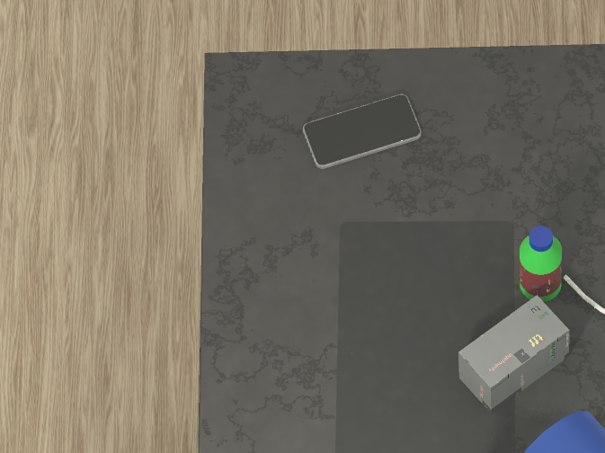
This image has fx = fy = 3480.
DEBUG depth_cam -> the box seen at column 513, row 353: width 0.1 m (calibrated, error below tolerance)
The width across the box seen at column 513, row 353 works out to 0.1 m.
